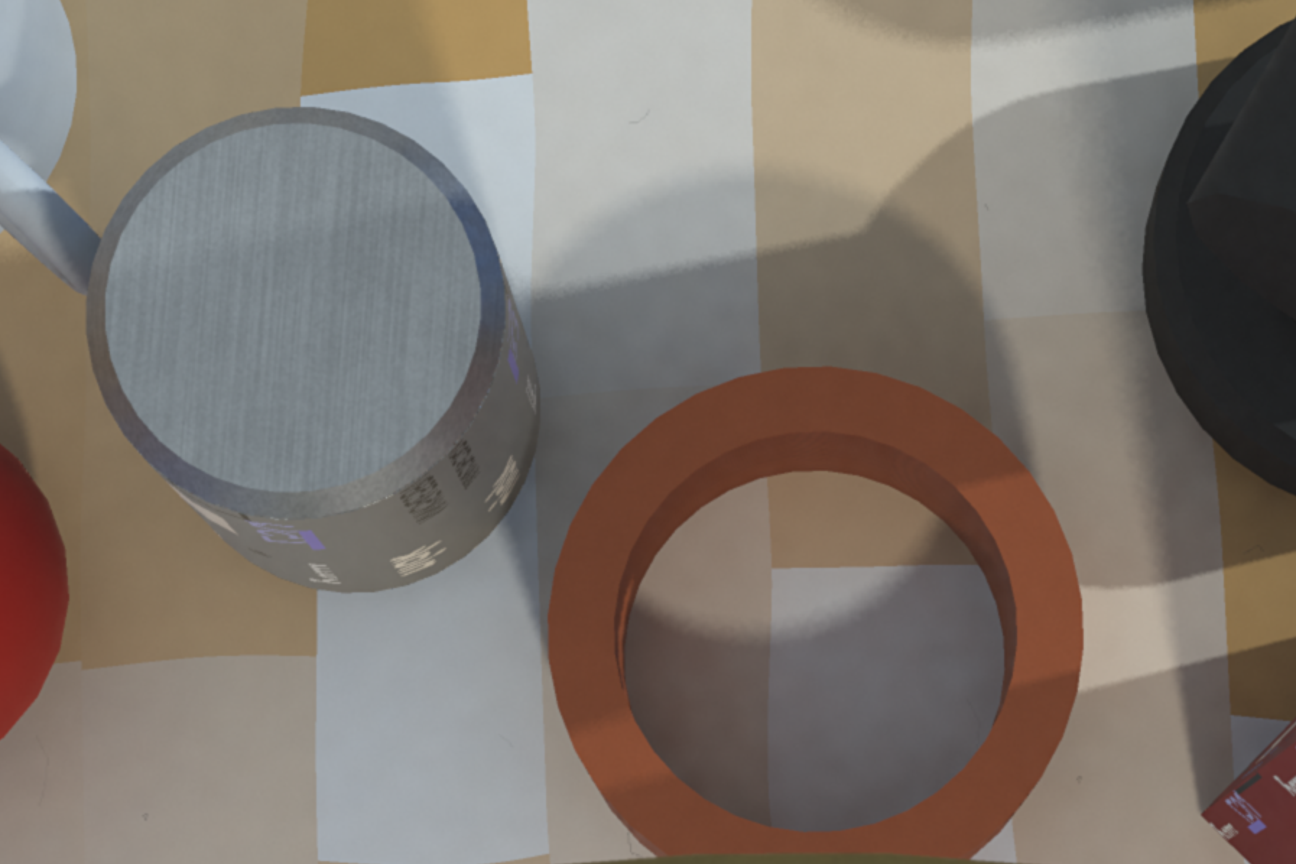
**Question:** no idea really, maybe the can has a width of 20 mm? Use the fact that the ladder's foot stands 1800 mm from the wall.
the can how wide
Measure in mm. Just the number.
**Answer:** 73

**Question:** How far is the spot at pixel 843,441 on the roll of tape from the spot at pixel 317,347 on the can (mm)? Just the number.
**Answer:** 117

